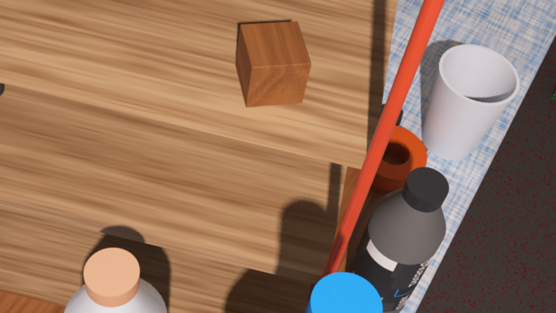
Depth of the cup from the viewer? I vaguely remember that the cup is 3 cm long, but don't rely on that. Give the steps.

Physical size ≈ 11.1 cm
Edges: (424, 144), (497, 52)
Size in the image = √((497 − 424)² + (144 − 52)²) = 117 px
Focal length ≈ 780 px
Distance = focal length × physical size / size in the image = 780 × 11.1 / 117 = 74.0 cm
